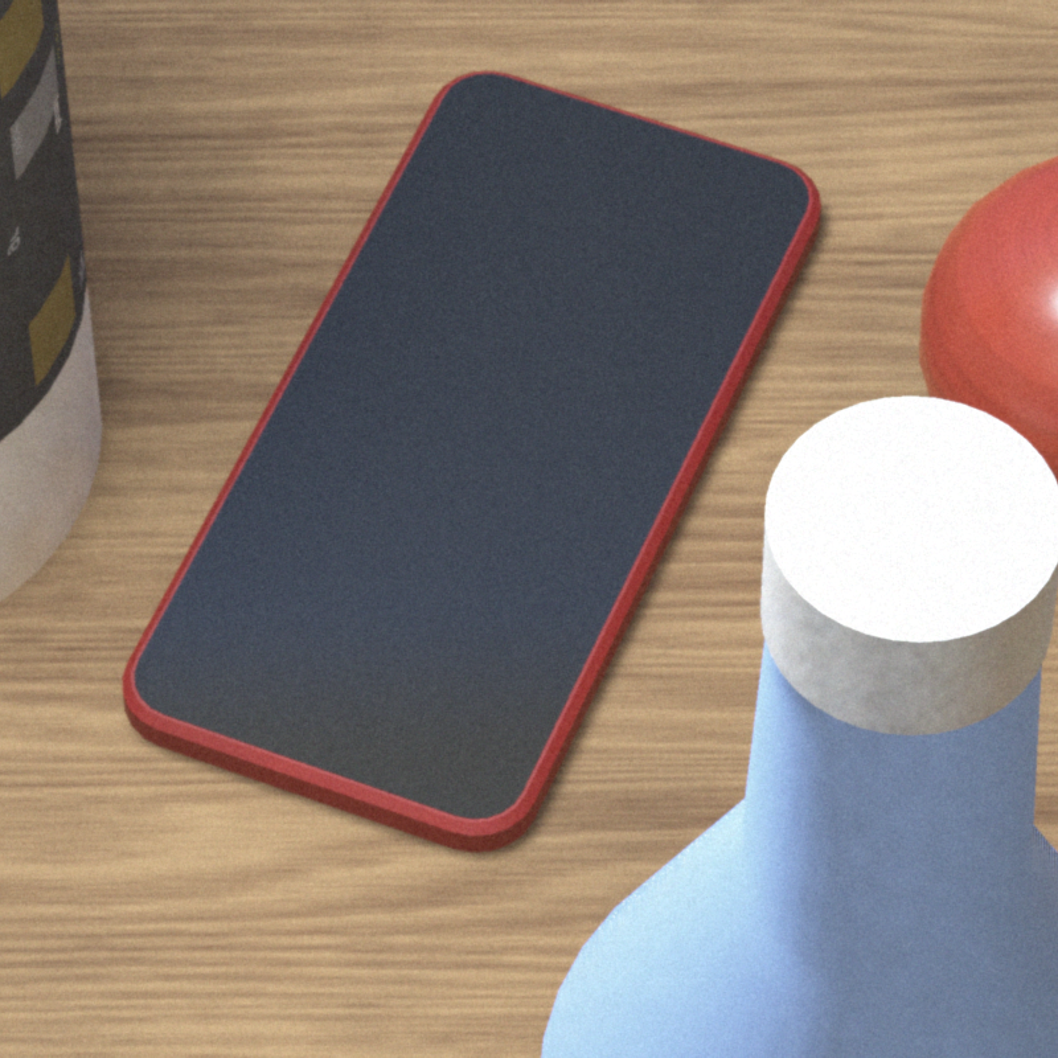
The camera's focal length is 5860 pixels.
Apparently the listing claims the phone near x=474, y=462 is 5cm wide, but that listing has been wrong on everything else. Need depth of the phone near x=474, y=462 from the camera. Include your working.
True size ≈ 7.1 cm
Edge pixels: (289, 365), (666, 548)
Apparent size = √((666 − 289)² + (548 − 365)²) = 419 px
Distance from the camera = focal length × true size / apparent size = 5860 × 7.1 / 419 = 99.3 cm
